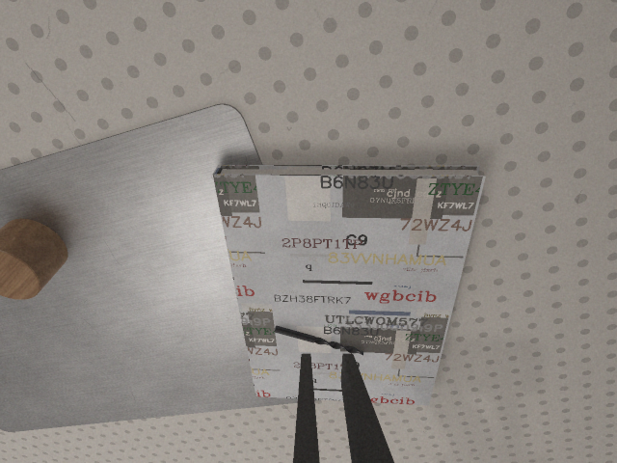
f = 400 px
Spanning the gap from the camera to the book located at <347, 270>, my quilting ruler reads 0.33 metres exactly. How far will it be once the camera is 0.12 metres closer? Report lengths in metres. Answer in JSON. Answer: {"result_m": 0.21}
